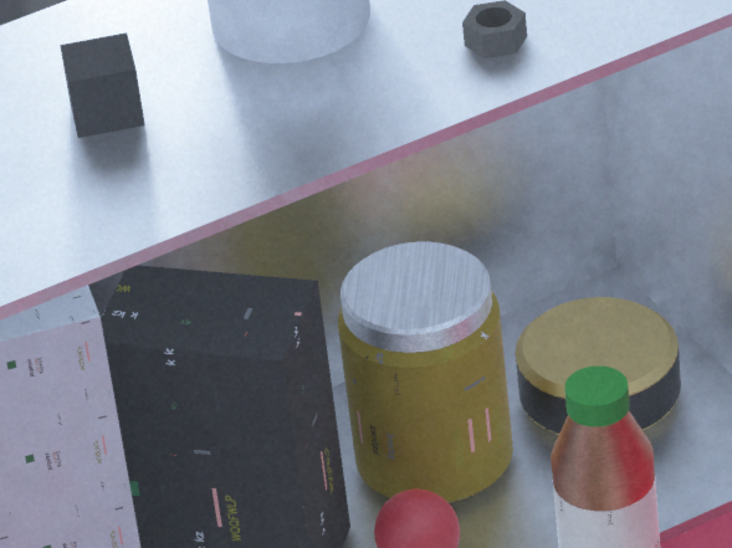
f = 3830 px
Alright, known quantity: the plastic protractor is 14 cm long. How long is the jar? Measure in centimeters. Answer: 13 cm
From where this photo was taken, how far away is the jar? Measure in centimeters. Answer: 190 cm
